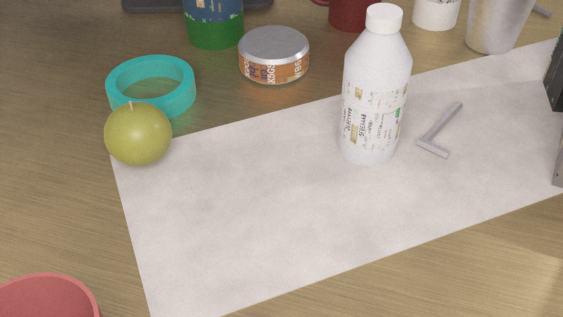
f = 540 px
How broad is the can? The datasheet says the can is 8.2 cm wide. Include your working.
Actual span ≈ 8.2 cm (from the question)
So the width is 8.2 cm.
